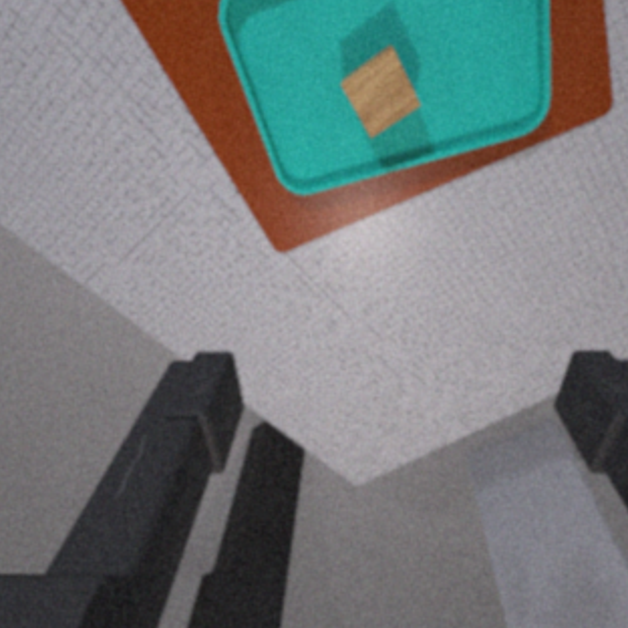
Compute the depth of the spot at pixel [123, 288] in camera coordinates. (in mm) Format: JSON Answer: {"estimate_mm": 510}
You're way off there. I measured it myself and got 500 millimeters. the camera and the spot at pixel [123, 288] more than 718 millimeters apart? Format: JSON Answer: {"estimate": false}
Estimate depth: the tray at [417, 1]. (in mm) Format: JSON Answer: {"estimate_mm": 307}
